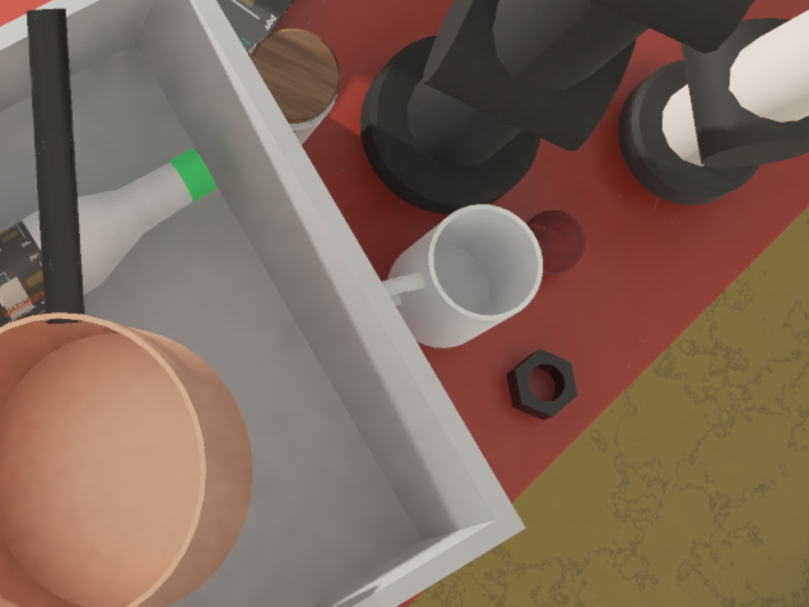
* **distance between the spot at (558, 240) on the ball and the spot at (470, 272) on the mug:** 0.2 ft.
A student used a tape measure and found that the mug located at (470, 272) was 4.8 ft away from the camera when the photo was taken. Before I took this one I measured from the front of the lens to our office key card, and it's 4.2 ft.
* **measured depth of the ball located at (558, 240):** 4.7 ft.
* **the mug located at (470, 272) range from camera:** 4.8 ft.
